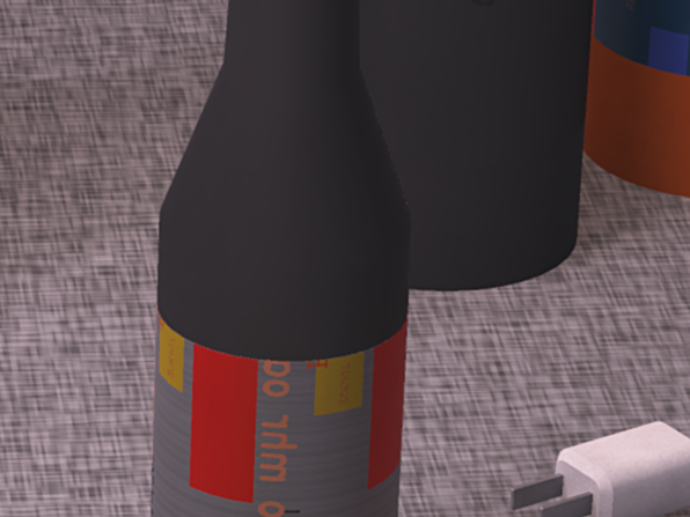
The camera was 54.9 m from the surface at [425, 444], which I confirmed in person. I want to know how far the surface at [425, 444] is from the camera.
That 54.9 m doesn't fit this picture. I'd estimate 54.9 inches.

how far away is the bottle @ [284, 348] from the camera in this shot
46.2 inches

